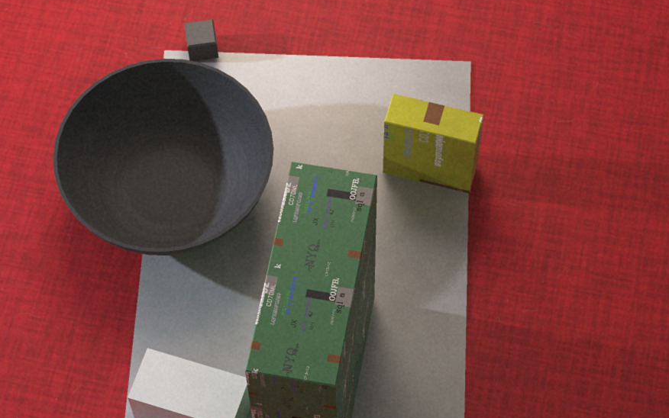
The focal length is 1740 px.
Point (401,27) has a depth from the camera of 152.9 cm.
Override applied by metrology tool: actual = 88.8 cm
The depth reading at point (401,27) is 88.8 cm.
